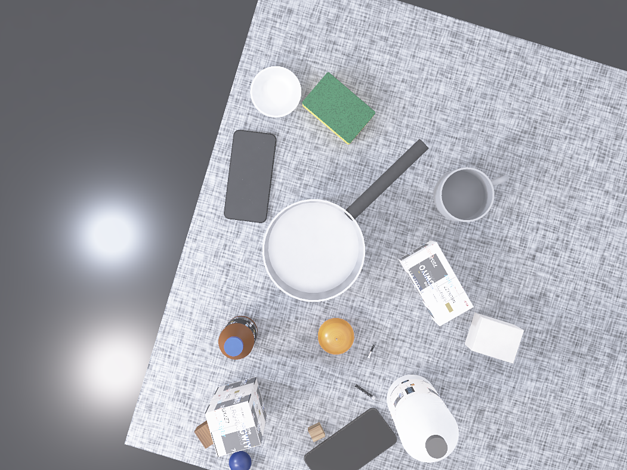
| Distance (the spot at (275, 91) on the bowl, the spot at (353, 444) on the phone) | 2.1 ft |
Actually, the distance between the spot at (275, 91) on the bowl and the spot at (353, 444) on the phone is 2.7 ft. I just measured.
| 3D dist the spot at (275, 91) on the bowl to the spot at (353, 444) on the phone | 2.7 ft |
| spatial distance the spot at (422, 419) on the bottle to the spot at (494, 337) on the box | 1.1 ft |
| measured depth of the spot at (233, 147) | 6.5 ft |
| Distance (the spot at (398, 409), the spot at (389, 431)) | 0.7 ft |
